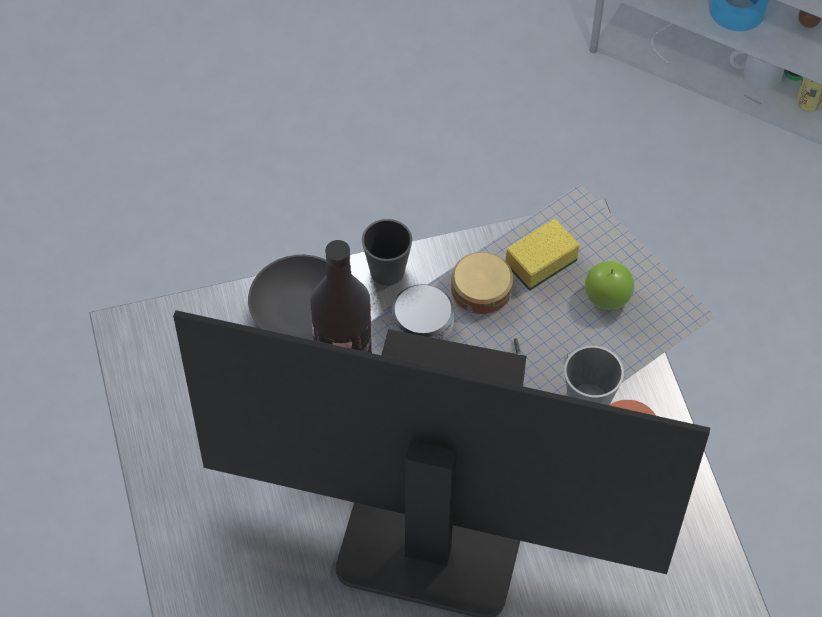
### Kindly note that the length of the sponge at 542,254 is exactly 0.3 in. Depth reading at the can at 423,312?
Estimated at 8.2 ft.

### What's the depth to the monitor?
6.9 ft.

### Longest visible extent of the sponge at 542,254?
That 0.3 in doesn't fit this picture. I'd estimate 0.3 ft.

